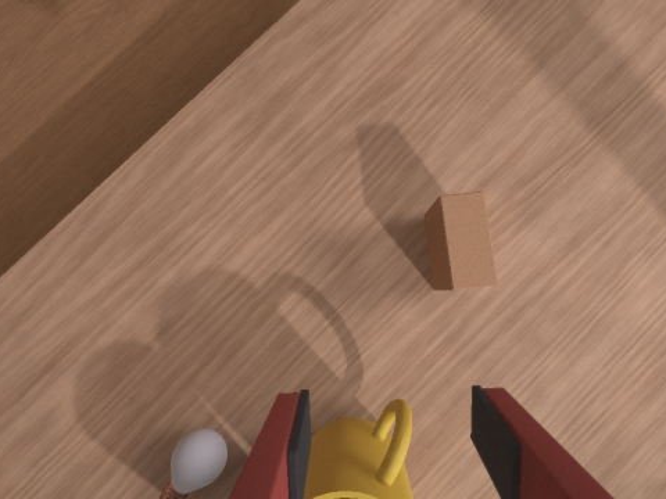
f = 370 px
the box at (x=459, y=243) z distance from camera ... 0.239 m
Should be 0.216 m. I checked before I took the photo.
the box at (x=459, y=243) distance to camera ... 0.216 m
